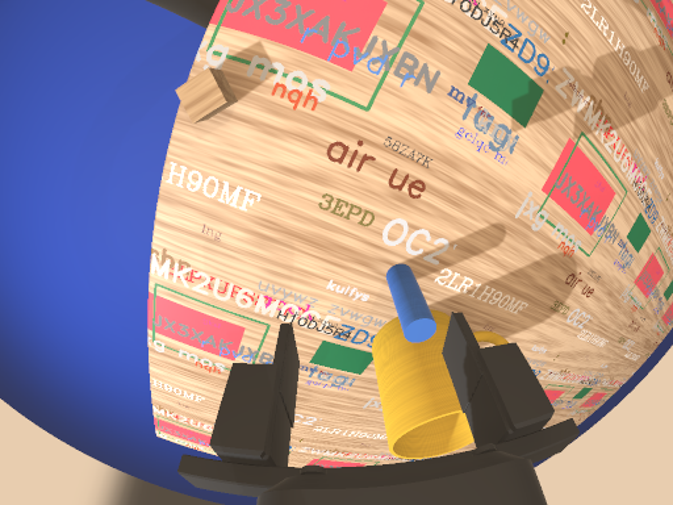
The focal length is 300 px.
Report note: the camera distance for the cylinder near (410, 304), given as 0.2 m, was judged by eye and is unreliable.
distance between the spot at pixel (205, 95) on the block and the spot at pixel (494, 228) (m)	0.23
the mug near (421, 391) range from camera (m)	0.18
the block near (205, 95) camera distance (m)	0.14
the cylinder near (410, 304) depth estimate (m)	0.19
